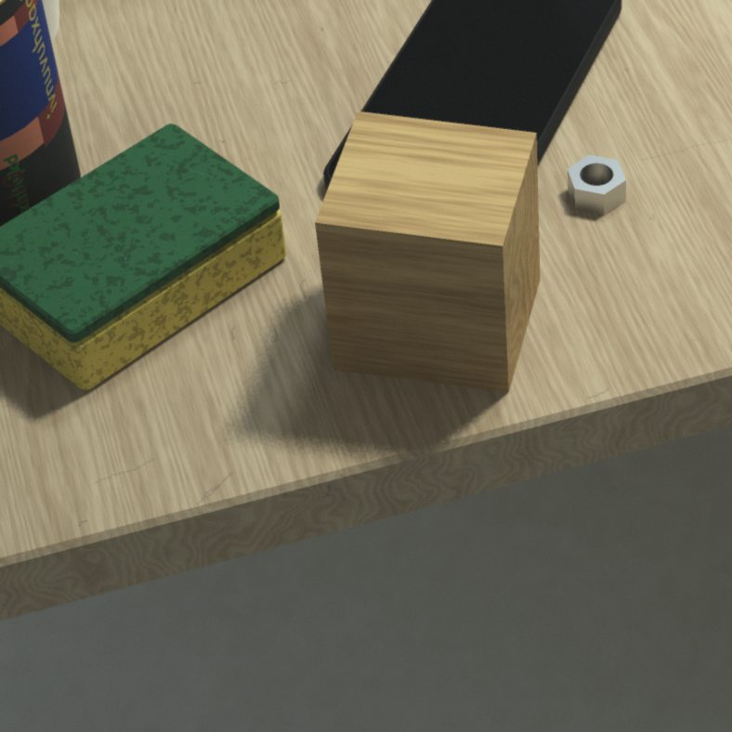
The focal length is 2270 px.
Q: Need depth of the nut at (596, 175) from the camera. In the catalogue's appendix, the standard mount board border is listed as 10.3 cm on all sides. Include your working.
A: Actual span ≈ 2.1 cm
Opposite edges: (568, 184), (625, 184)
Apparent span = 625 - 568 = 57 px
Depth = focal length * actual span / apparent span = 2270 * 2.1 / 57 = 83.6 cm
